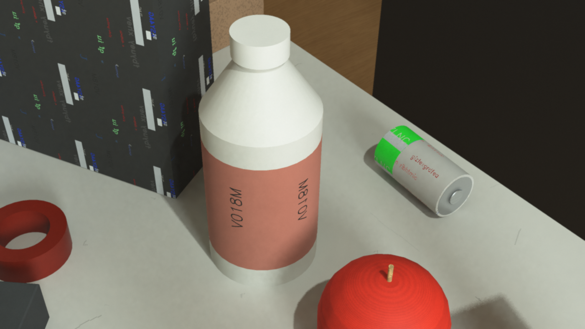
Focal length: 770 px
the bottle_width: 64 millimetres.
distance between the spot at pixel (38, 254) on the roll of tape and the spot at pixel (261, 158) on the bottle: 154 millimetres.
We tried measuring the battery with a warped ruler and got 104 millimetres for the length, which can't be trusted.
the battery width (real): 32 millimetres.
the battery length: 68 millimetres.
